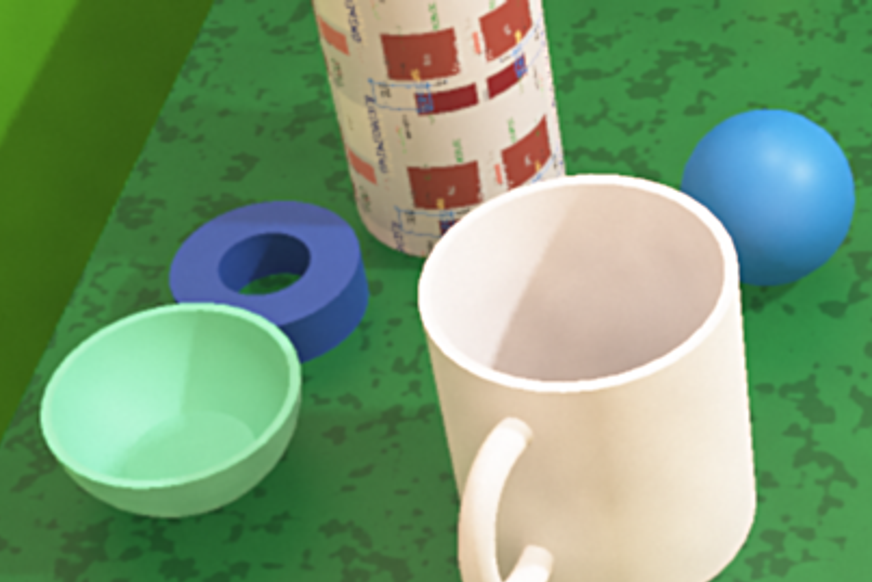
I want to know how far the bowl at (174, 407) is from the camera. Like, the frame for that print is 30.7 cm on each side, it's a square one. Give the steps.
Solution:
Actual span ≈ 8.2 cm
Edge pixels: (42, 409), (297, 409)
Span in the image = 297 − 42 = 255 px
Focal length ≈ 2520 px
Depth = focal length × actual span ÷ span in the image = 2520 × 8.2 ÷ 255 = 81.0 cm
